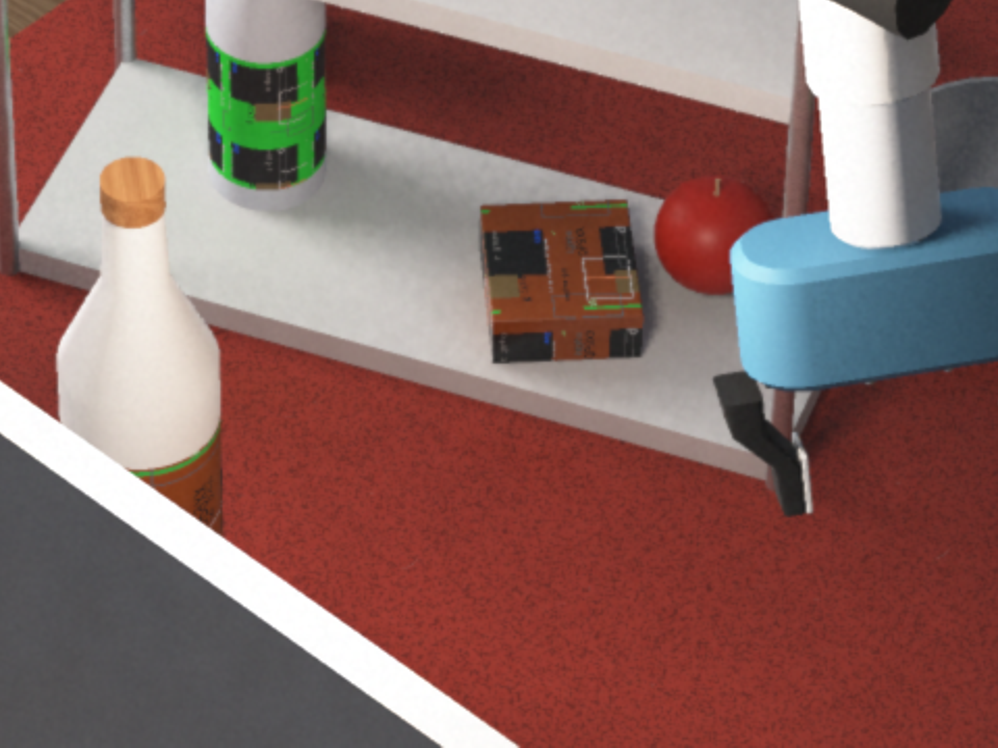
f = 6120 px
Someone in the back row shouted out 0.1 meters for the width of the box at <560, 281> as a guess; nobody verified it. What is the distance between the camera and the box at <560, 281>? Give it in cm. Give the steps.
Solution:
Actual size ≈ 7.7 cm
Edge pixels: (486, 284), (637, 277)
Size in the image = sqrt((637 - 486)^2 + (284 - 277)^2) = 151 px
Depth = focal length * actual size / size in the image = 6120 * 7.7 / 151 = 312.1 cm
